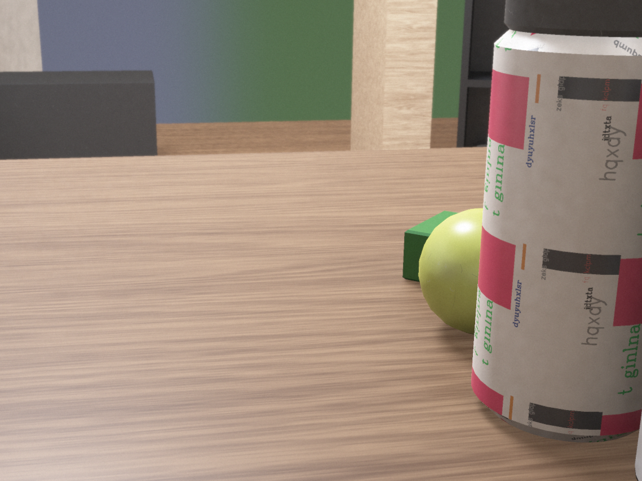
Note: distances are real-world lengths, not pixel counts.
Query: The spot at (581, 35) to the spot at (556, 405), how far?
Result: 122 mm
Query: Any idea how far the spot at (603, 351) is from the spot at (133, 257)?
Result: 289 mm
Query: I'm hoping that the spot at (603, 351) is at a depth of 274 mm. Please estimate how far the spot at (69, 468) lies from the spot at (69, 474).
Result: 4 mm
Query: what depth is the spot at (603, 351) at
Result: 295 mm
